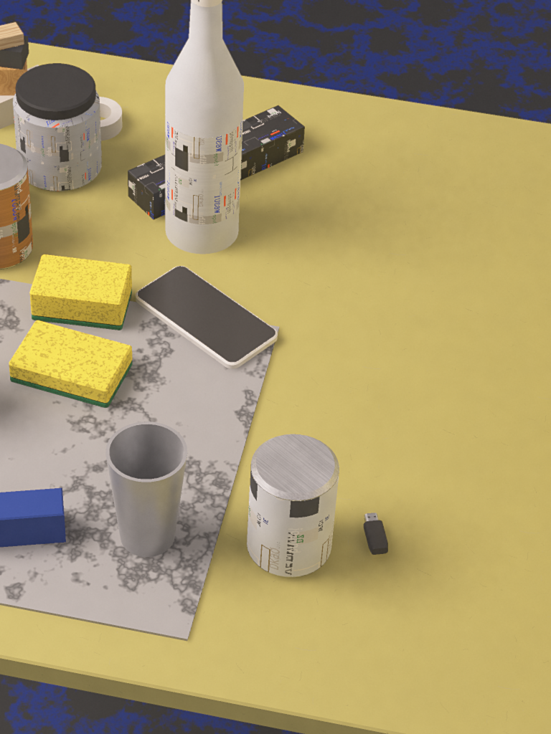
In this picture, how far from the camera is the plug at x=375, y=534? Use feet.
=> 5.2
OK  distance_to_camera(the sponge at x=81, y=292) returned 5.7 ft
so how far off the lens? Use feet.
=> 5.7
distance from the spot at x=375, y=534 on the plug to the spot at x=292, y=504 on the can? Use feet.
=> 0.4
